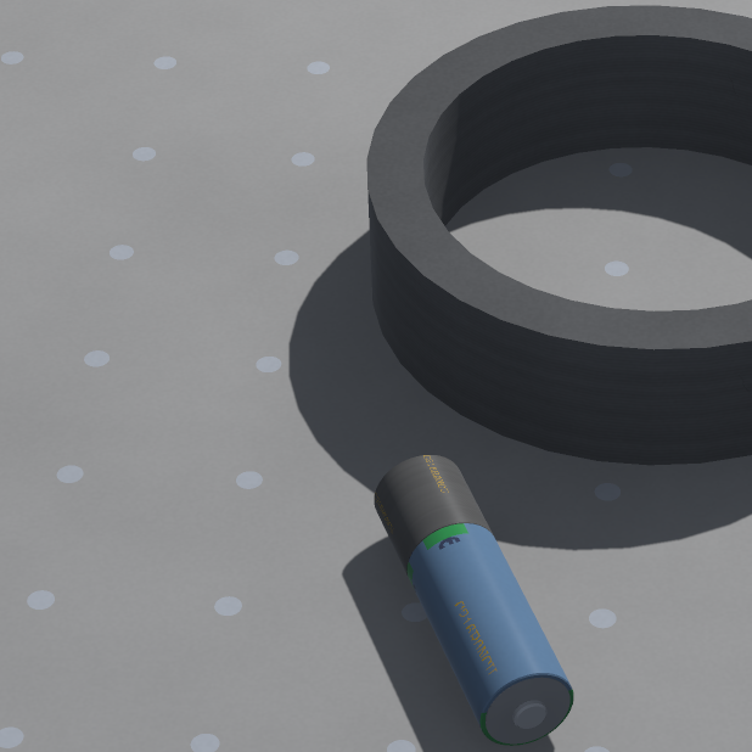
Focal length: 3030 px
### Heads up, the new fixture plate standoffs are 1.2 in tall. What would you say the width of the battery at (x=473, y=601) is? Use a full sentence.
The width across the battery at (x=473, y=601) works out to 0.5 in.

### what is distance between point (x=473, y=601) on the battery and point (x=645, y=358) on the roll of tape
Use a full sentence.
Measured point to point, point (x=473, y=601) on the battery and point (x=645, y=358) on the roll of tape are 2.1 in apart.

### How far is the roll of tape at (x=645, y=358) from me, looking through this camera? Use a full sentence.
The z-distance from the camera to the roll of tape at (x=645, y=358) is 18.4 in.

